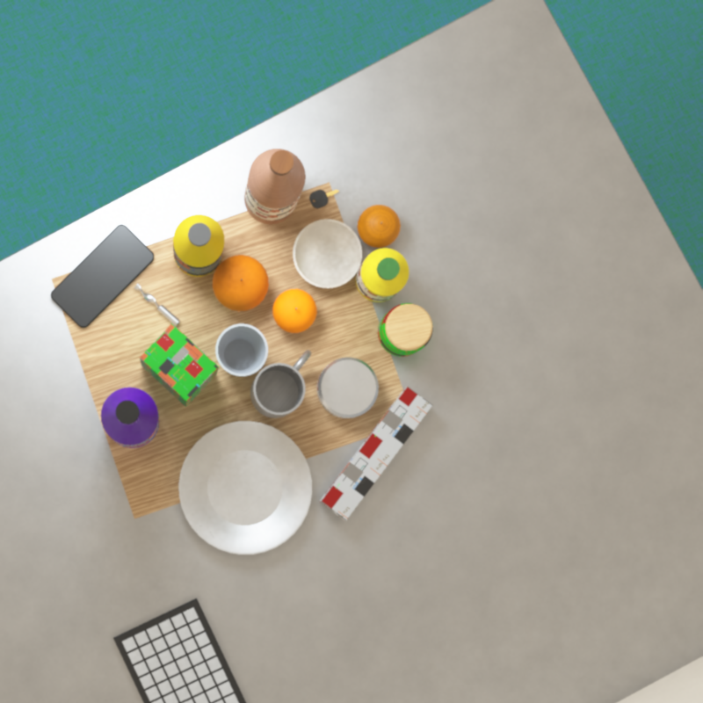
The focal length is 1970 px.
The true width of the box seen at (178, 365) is 9 centimeters.
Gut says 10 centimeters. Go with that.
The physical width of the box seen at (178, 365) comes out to 9 centimeters.
